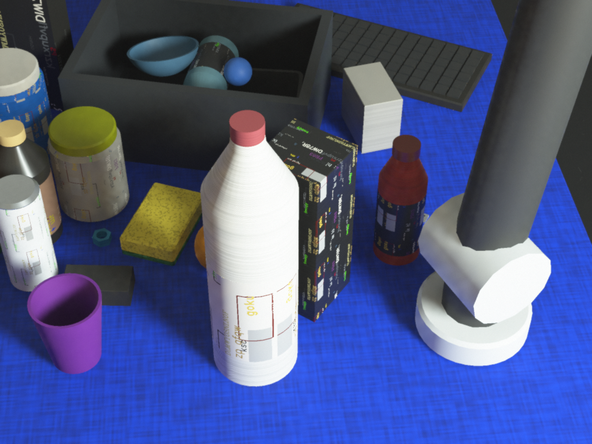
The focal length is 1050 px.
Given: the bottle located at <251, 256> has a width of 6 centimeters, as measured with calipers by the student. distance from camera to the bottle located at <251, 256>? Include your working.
Actual size = 6.0 cm (your figure)
Edges: (205, 248), (298, 248)
Apparent size = 298 - 205 = 93 px
Distance = focal length × actual size / apparent size = 1050 × 6.0 / 93 = 67.7 cm
